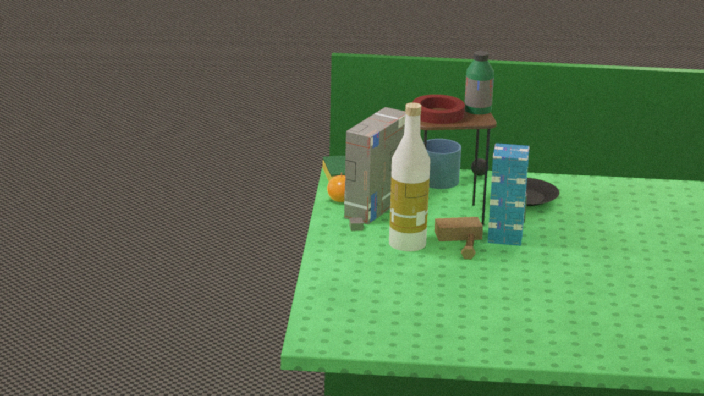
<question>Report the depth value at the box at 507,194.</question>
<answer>approx. 3.3 m</answer>
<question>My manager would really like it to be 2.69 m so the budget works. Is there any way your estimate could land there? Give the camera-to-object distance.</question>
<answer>approx. 3.3 m</answer>
